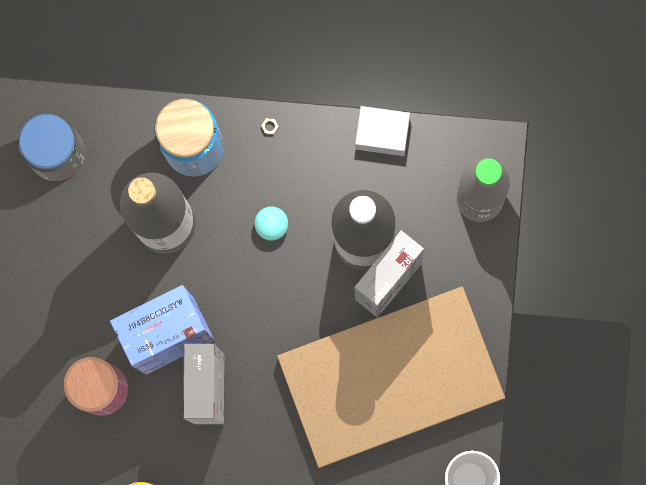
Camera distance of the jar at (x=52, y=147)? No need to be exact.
9 feet

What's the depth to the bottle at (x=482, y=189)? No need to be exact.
9 feet

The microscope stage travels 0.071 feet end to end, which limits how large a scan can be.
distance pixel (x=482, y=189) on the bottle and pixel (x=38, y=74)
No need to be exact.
4 feet

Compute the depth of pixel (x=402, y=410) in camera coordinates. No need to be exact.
9 feet

